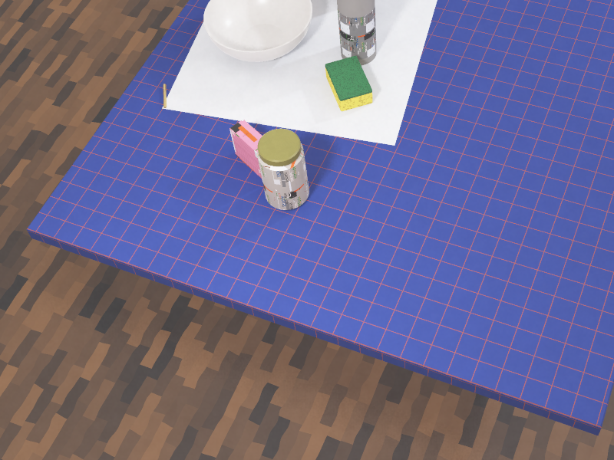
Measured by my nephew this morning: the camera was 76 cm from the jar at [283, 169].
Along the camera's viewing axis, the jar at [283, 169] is 76 cm out.
